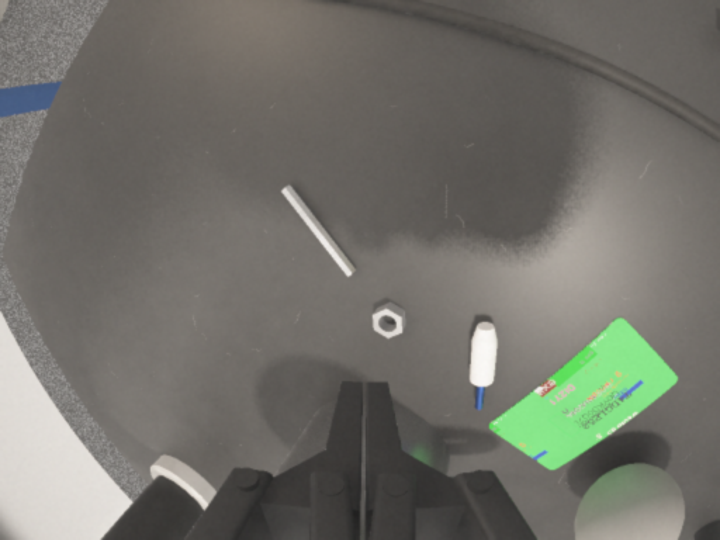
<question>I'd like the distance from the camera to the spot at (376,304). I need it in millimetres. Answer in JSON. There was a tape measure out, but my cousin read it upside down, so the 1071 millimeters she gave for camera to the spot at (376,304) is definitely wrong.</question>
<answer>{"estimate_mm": 167}</answer>
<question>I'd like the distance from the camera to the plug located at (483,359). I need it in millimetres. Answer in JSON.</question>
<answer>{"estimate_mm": 147}</answer>
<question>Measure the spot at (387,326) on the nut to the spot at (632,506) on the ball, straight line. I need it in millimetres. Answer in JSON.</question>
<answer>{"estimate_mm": 148}</answer>
